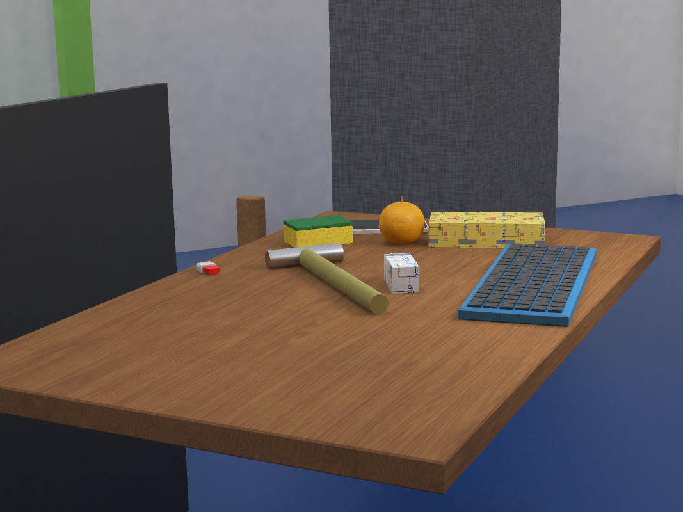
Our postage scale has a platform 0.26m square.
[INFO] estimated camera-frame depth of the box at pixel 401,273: 1.5m
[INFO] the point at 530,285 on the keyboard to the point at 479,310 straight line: 0.12m
